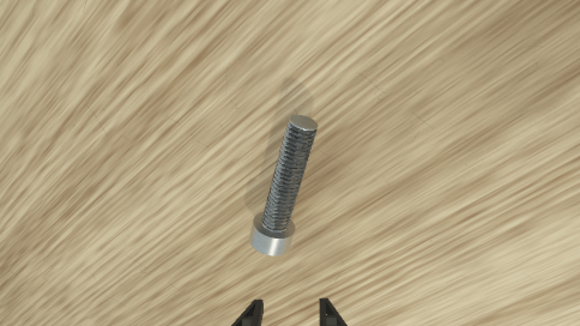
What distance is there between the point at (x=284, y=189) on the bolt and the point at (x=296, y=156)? 22 mm or so.
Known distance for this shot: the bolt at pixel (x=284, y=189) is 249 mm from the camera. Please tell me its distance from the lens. The camera is 249 mm from the bolt at pixel (x=284, y=189).
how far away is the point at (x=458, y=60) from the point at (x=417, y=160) It comes to 55 mm.
